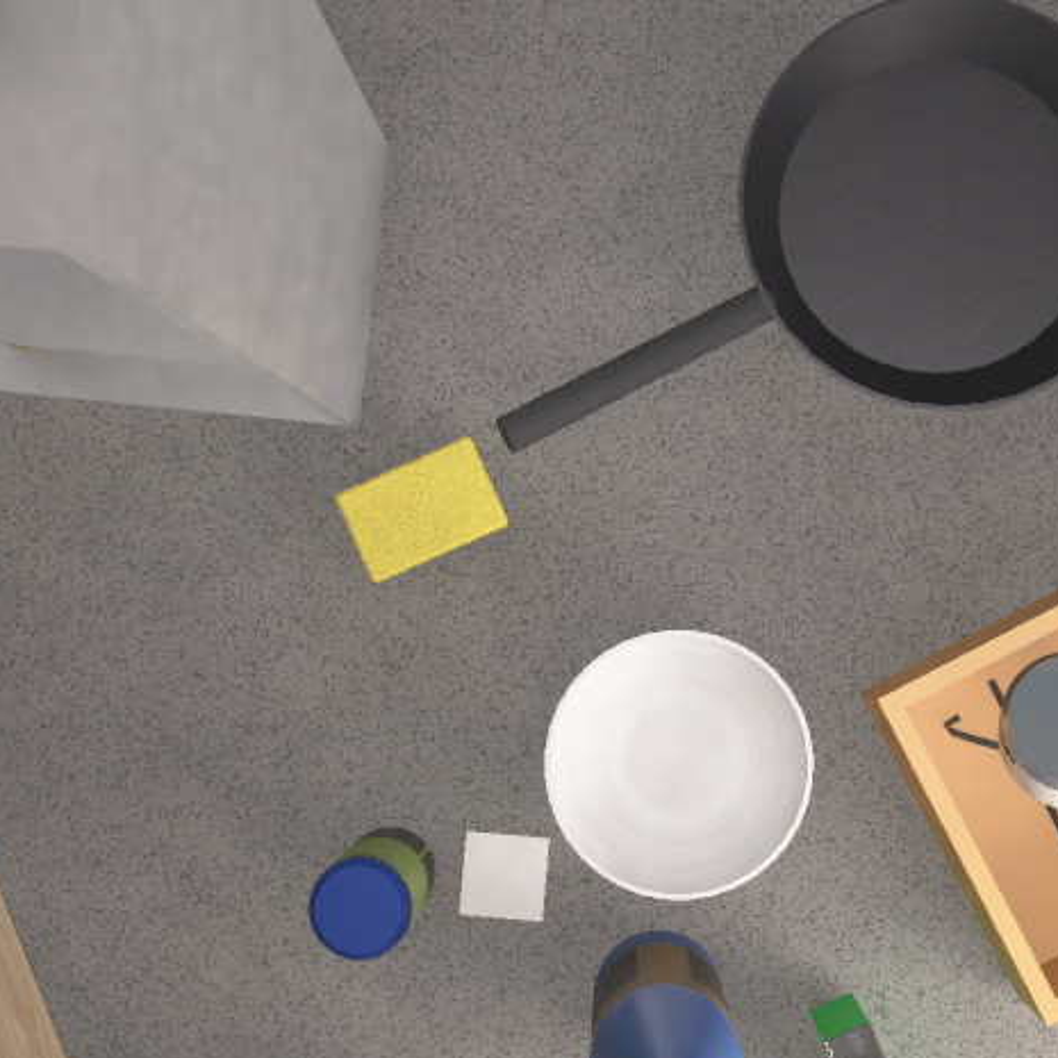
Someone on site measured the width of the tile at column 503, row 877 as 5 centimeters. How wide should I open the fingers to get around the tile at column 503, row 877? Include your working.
Real span = 5.0 cm, as given
There's nothing to calculate: the width is 5.0 cm.
